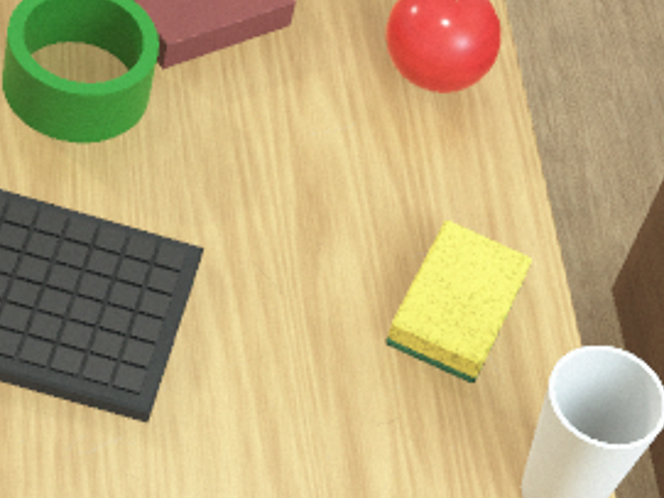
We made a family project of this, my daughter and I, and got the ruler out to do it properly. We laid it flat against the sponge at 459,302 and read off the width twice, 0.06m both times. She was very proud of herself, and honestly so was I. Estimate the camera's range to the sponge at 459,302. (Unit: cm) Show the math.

True size ≈ 6.0 cm (from the question)
Edges: (414, 280), (503, 322)
Size in the image = √((503 − 414)² + (322 − 280)²) = 98 px
Focal length ≈ 2350 px
Depth = focal length × true size ÷ size in the image = 2350 × 6.0 ÷ 98 = 143.9 cm
